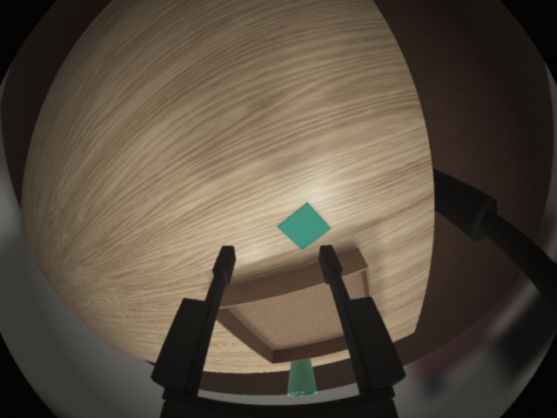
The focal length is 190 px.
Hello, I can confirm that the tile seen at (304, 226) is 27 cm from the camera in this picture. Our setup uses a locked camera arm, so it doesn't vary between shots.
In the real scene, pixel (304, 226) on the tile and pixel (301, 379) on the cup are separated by 45.8 cm, point to point.
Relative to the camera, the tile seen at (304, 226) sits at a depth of 27 cm.
